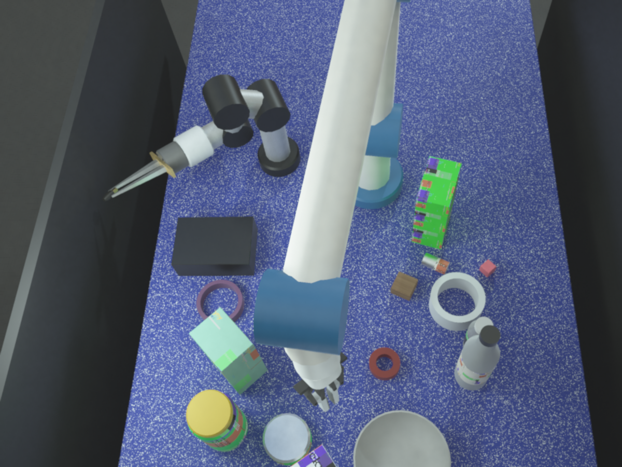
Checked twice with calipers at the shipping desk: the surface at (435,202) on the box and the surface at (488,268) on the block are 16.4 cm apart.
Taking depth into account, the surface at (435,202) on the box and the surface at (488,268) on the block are 16.4 cm apart.
